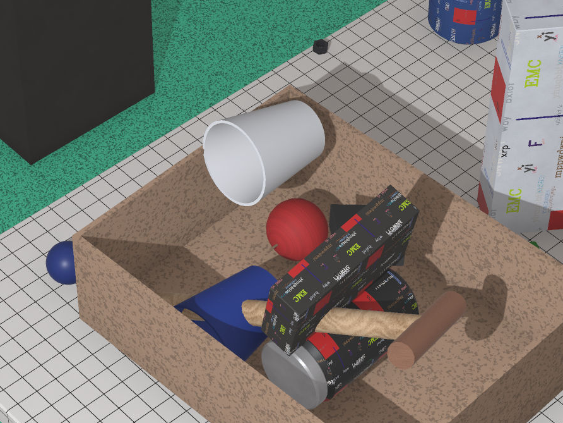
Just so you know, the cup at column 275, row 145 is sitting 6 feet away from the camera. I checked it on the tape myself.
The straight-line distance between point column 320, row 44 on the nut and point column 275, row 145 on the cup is 1 foot.
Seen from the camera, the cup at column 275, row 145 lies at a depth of 6 feet.
